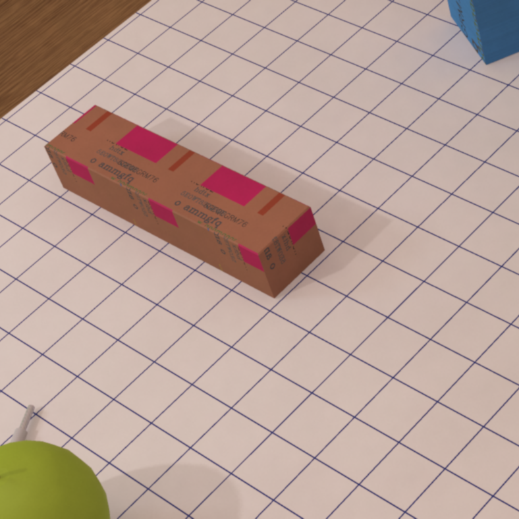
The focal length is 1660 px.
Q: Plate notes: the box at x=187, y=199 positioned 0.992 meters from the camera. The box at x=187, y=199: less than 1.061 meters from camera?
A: Yes.
